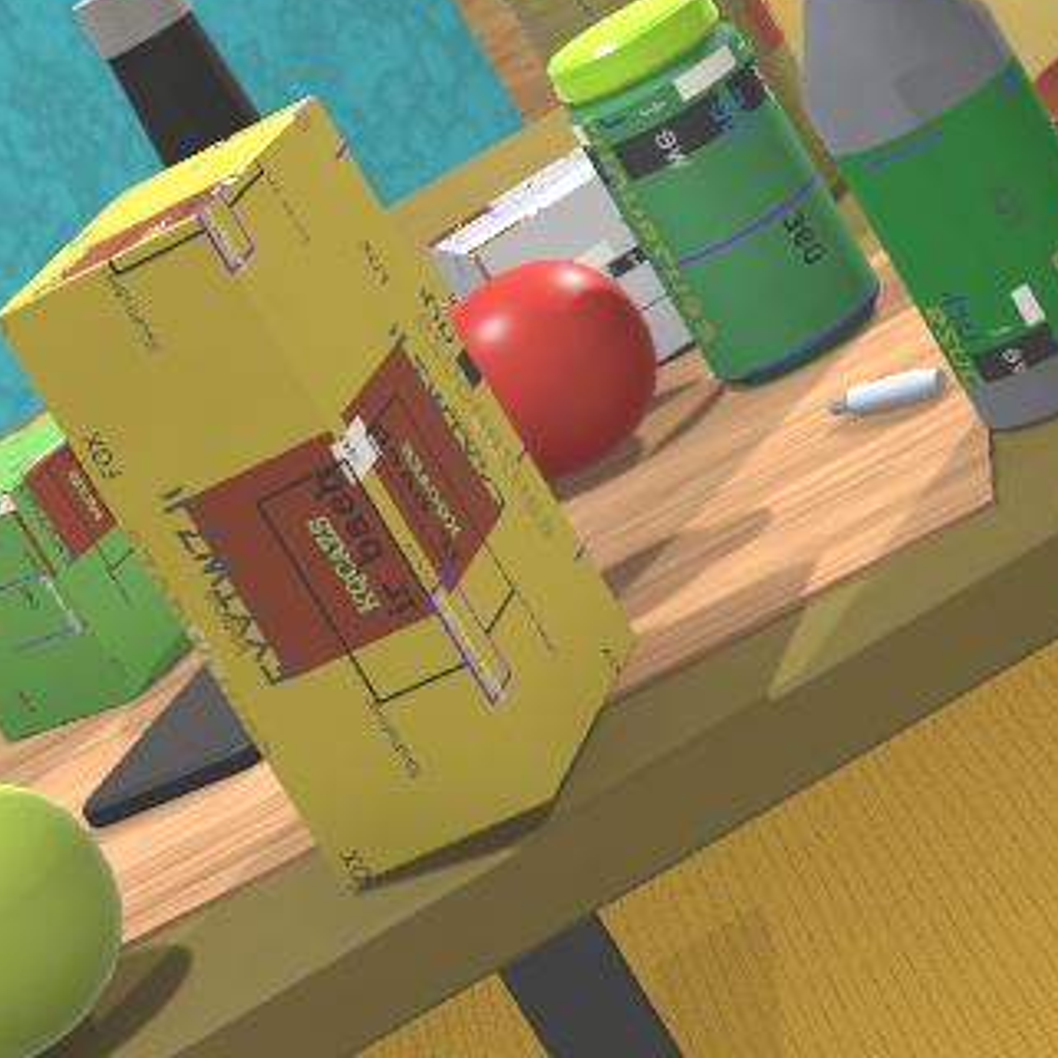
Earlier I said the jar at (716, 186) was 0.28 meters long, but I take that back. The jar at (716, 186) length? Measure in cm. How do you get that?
Depth ≈ 133.7 cm
Opposite edges: (617, 15), (812, 356)
Span in the image = √((812 - 617)² + (356 - 15)²) = 393 px
Focal length ≈ 4090 px
Physical span = depth · span in the image / focal length = 133.7 · 393 / 4090 = 12.8 cm
